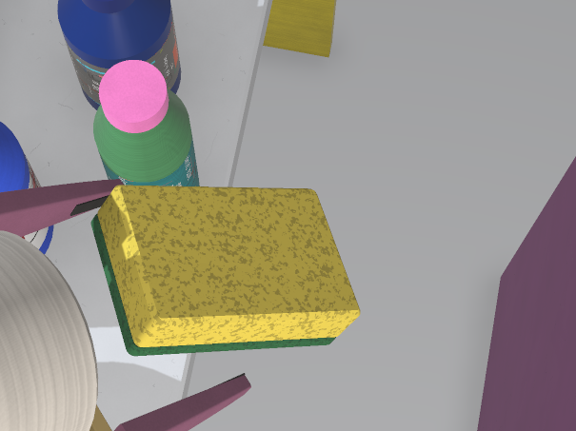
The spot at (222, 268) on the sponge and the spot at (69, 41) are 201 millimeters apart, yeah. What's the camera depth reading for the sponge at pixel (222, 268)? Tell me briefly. The depth is 541 millimeters.
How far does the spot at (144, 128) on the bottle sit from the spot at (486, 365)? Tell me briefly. It comes to 938 millimeters.
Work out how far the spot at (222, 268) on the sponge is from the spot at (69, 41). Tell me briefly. 201 millimeters
